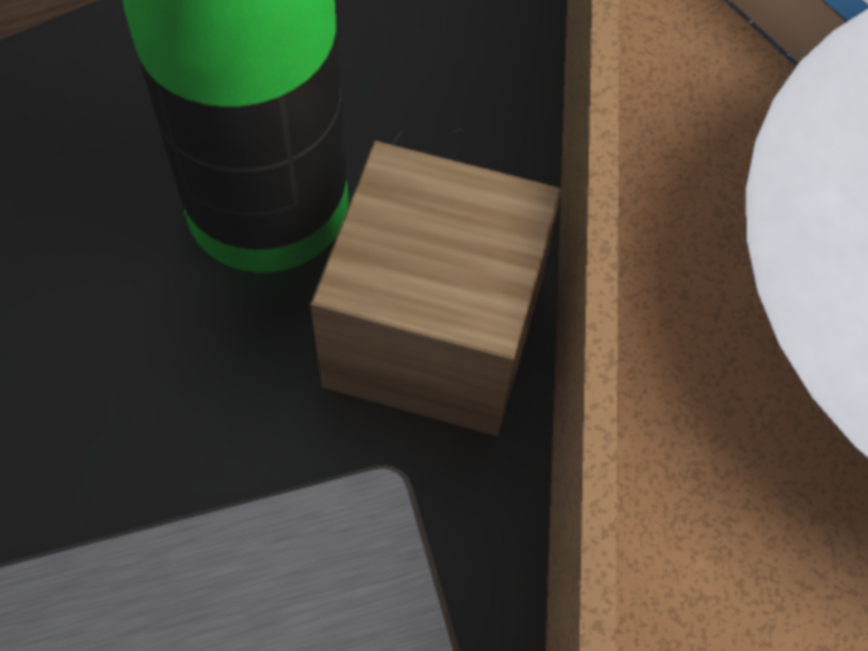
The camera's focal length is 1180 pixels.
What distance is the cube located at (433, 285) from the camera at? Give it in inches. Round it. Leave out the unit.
13

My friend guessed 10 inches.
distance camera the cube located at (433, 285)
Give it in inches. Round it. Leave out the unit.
13

